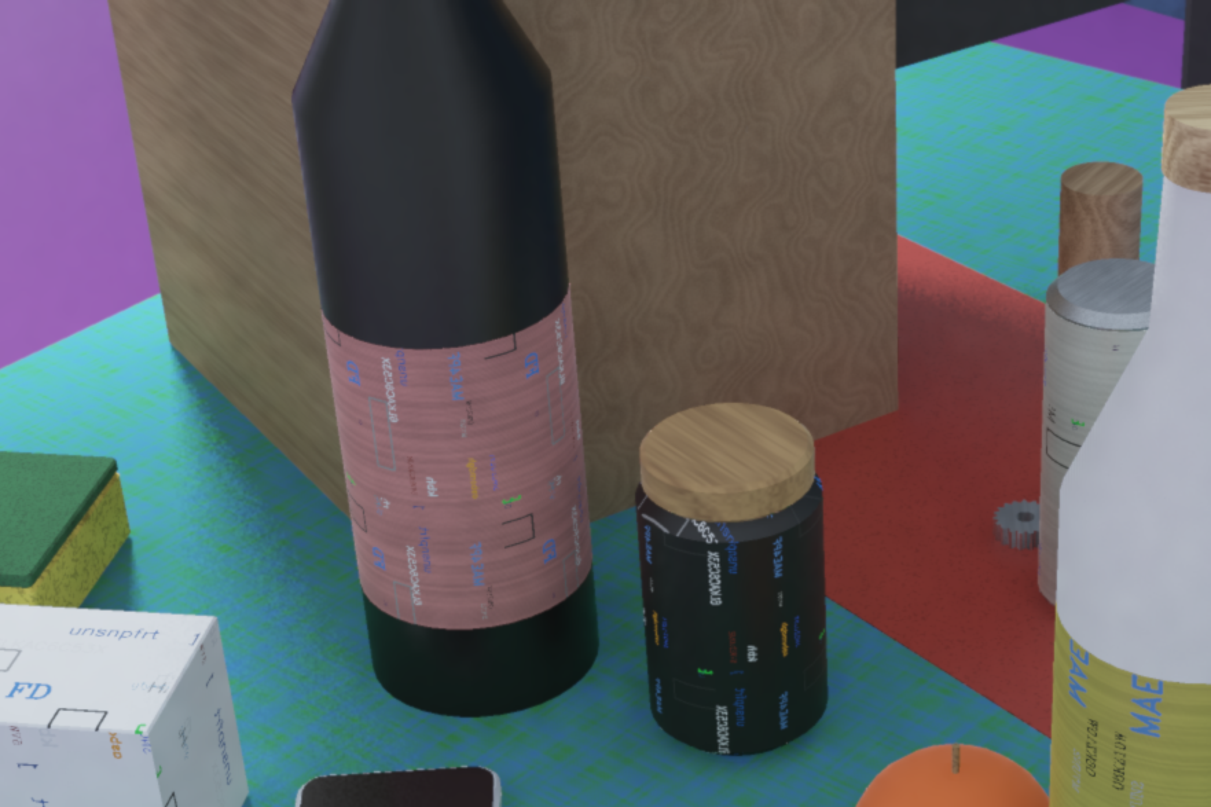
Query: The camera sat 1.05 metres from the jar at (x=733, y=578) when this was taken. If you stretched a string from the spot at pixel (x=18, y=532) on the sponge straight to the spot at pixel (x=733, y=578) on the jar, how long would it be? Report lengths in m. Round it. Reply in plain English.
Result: Taking depth into account, the spot at pixel (x=18, y=532) on the sponge and the spot at pixel (x=733, y=578) on the jar are 0.38 metres apart.
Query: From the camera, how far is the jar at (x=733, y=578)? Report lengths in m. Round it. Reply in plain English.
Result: Along the camera's viewing axis, the jar at (x=733, y=578) is 1.05 metres out.
